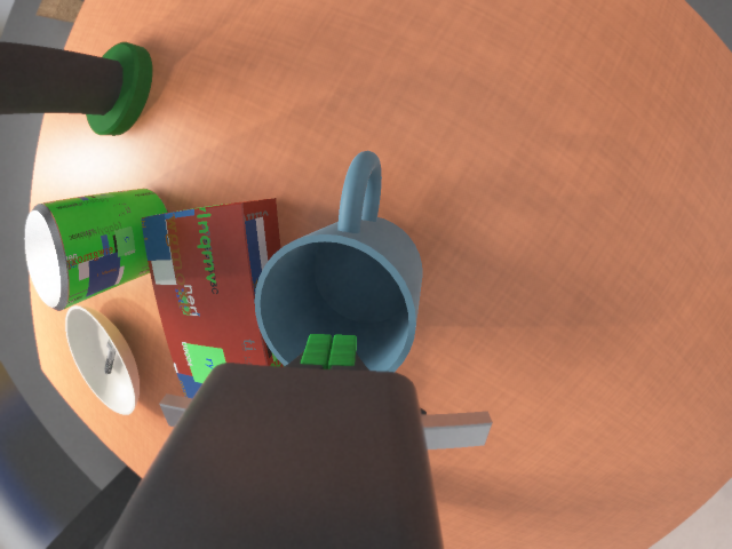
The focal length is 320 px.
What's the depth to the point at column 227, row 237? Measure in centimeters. 17.6 cm.
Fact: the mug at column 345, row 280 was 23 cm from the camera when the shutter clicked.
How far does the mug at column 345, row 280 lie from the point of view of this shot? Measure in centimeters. 23 cm.
